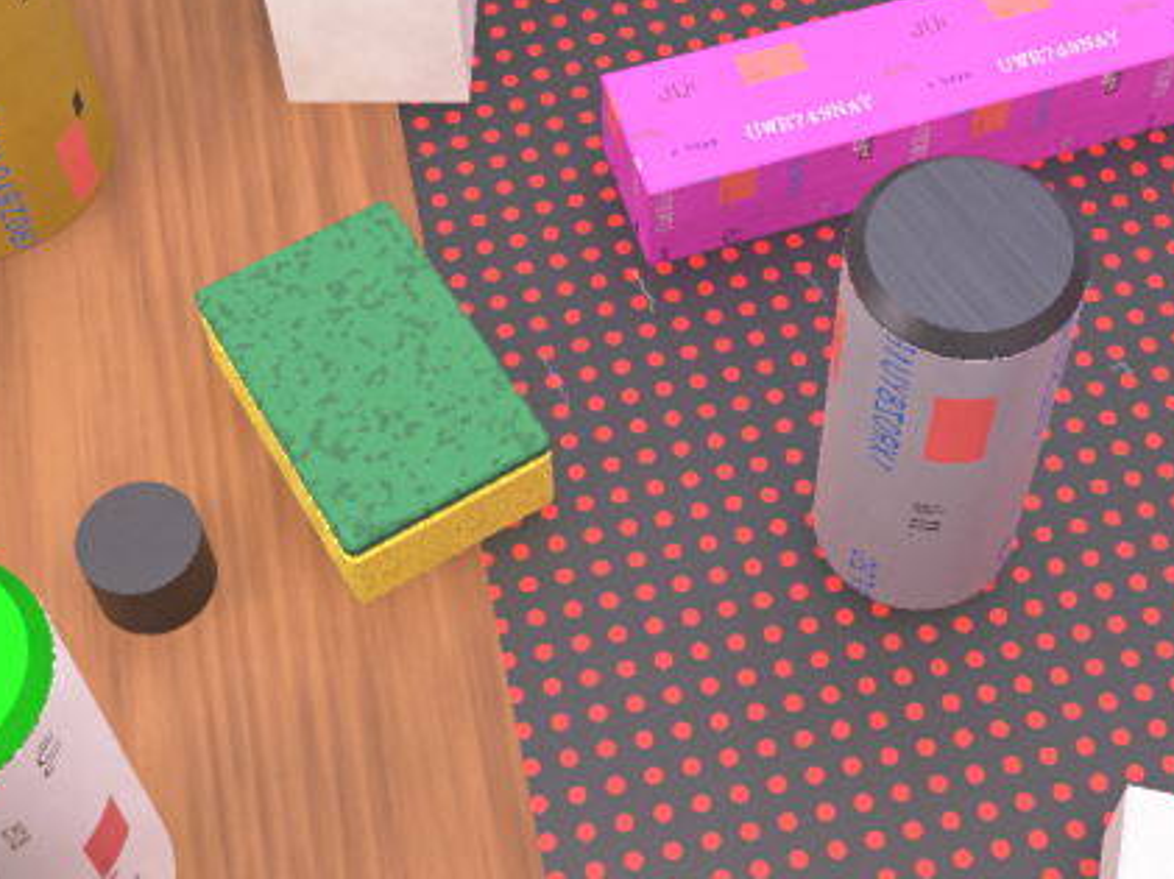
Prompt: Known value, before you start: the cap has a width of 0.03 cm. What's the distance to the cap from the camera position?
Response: roughly 0.54 m

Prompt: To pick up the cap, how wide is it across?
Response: I think there's been a mix-up: it looks like 0.03 m, not 0.03 cm.

